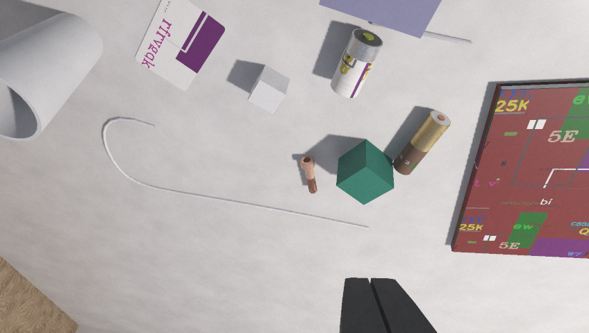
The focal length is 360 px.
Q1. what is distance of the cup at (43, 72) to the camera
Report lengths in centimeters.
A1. approx. 26.6 cm

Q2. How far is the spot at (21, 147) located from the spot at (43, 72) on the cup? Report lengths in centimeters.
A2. approx. 26 cm

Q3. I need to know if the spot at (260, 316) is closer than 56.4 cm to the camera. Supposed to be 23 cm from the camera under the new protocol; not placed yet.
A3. no

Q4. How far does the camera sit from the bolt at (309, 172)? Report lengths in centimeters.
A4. approx. 39.7 cm

